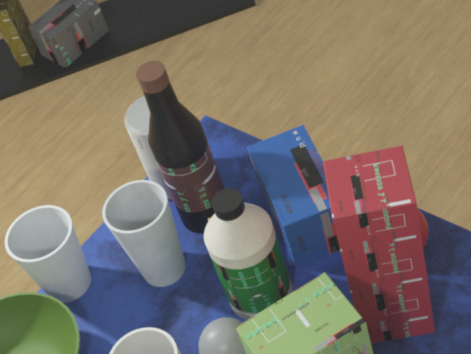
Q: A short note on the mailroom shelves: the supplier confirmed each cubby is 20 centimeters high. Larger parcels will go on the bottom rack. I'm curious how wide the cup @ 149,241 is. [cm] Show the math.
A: Depth ≈ 103.7 cm
Edges: (124, 250), (172, 216)
Size in the image = sqrt((172 - 124)^2 + (250 - 216)^2) = 59 px
Focal length ≈ 990 px
Real size = depth * size in the image / focal length = 103.7 * 59 / 990 = 6.2 cm
